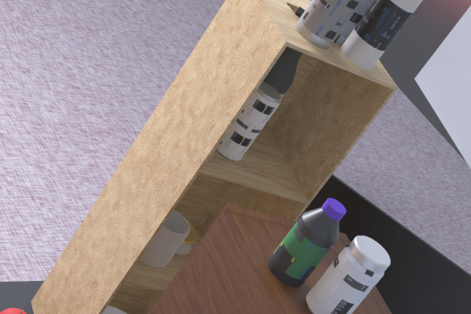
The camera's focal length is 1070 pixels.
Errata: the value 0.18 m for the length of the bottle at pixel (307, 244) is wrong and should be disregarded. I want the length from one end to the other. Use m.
0.13 m
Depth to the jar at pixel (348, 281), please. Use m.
1.37 m
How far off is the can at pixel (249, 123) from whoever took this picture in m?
1.72 m
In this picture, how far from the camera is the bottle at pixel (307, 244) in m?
1.39 m
